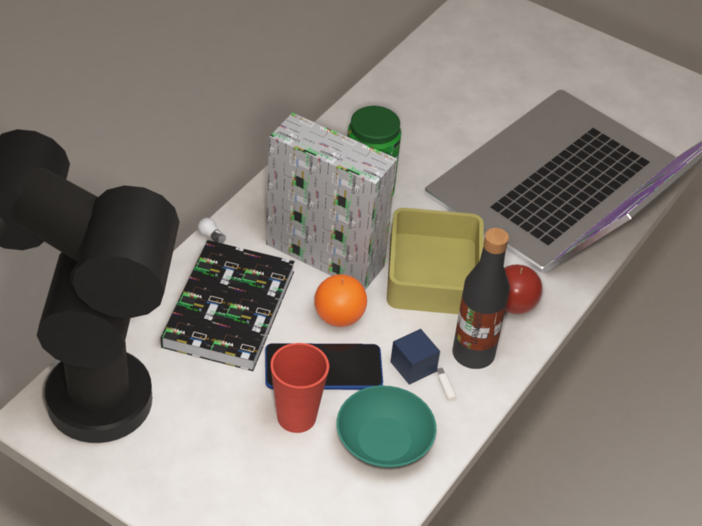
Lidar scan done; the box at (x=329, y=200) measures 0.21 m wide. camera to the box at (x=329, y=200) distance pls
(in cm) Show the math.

Actual size = 21.0 cm (your figure)
Endpoints: (267, 174), (388, 228)
Apparent size = √((388 - 267)² + (228 - 174)²) = 133 px
Focal length ≈ 1430 px
Depth = focal length · actual size / apparent size = 1430 · 21.0 / 133 = 225.8 cm
